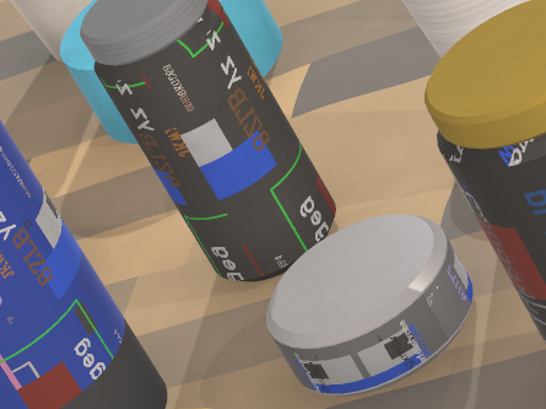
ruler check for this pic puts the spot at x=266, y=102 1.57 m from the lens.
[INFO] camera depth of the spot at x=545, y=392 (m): 1.4
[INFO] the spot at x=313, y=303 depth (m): 1.48
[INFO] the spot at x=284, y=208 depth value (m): 1.58
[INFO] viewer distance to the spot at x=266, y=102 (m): 1.57
